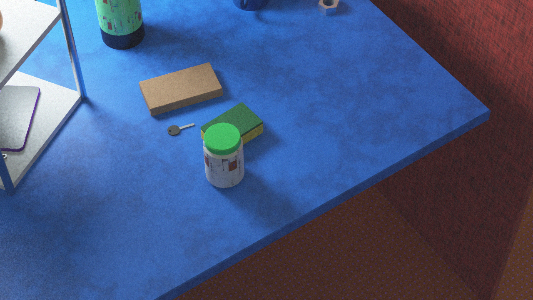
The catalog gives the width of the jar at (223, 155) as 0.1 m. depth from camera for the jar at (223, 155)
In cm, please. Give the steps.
True span ≈ 10.0 cm (given)
Edges: (204, 156), (243, 154)
Apparent span = √((243 − 204)² + (156 − 154)²) = 39 px
Focal length ≈ 960 px
Distance from the camera = focal length × true span / apparent span = 960 × 10.0 / 39 = 246.2 cm
